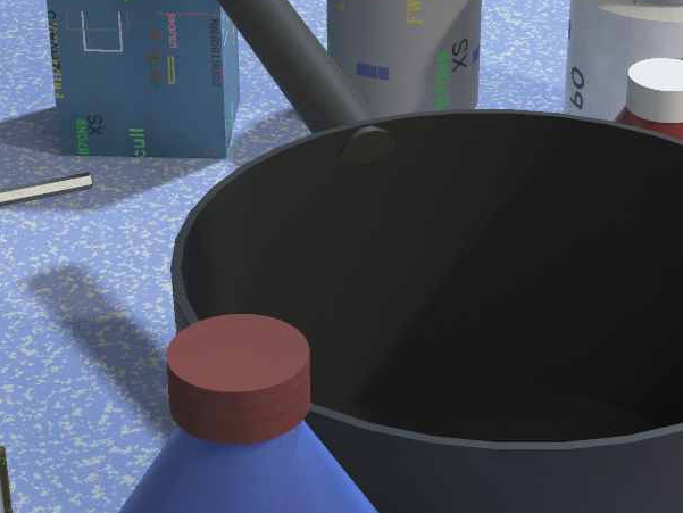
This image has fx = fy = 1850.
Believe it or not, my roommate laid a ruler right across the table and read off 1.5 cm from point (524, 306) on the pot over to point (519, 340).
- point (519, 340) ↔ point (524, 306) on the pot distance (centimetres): 1.5
